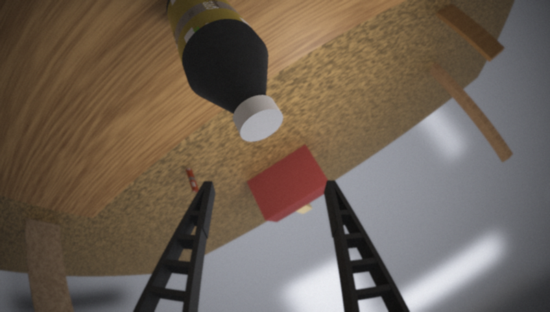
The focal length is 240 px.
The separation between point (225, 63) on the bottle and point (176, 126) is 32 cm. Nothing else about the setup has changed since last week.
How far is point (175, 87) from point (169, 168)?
approx. 182.1 cm
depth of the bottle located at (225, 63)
approx. 16.1 cm
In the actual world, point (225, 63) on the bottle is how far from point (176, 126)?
32 cm
